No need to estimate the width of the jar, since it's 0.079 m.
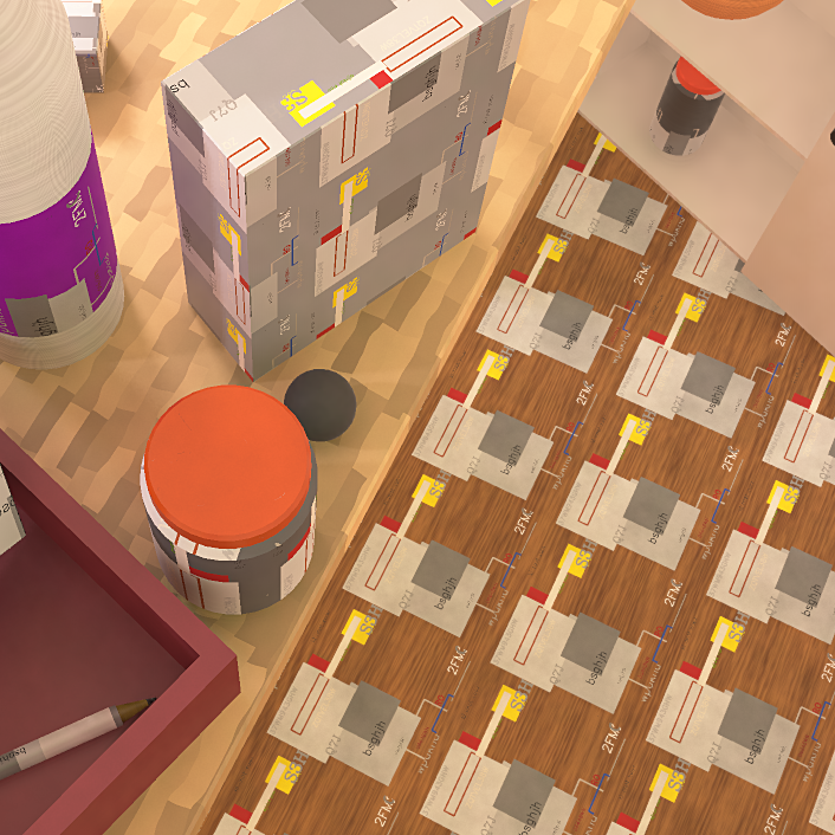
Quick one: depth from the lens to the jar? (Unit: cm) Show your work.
Actual size = 7.9 cm (as stated)
Edges: (143, 500), (316, 500)
Size in pixels = 316 − 143 = 173 px
Focal length ≈ 1460 px
Distance from the camera = focal length × actual size ÷ size in pixels = 1460 × 7.9 ÷ 173 = 66.7 cm
